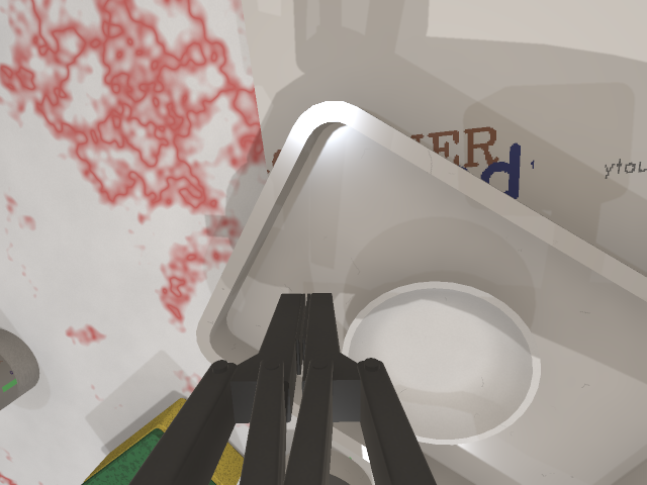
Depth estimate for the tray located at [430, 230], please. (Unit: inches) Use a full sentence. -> The tray located at [430, 230] is at a depth of 6.1 inches.
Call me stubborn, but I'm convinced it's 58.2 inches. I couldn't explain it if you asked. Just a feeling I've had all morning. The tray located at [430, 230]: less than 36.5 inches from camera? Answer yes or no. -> Yes.
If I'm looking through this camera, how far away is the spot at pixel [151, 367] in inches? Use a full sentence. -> The spot at pixel [151, 367] has a depth from the camera of 8.8 inches.
